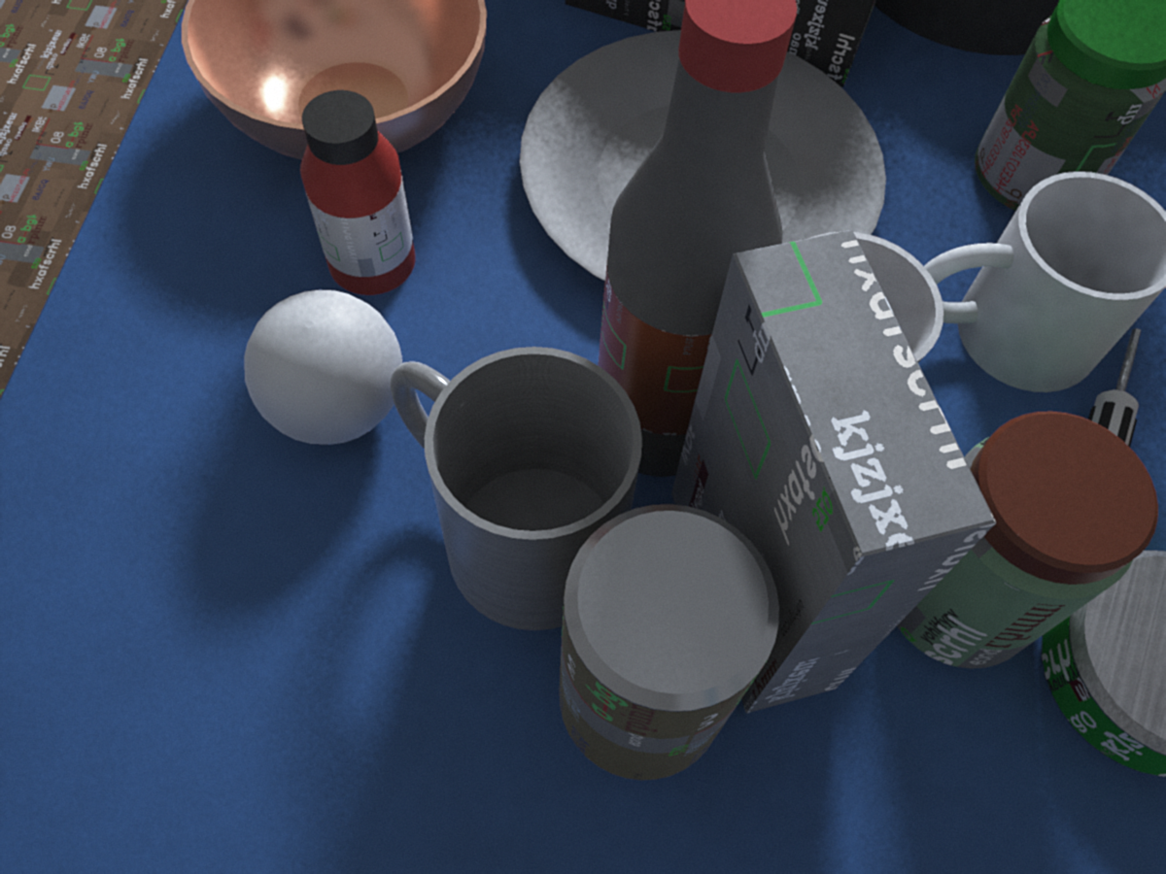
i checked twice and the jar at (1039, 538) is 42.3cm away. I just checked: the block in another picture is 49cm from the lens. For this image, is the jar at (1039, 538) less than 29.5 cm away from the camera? Nope
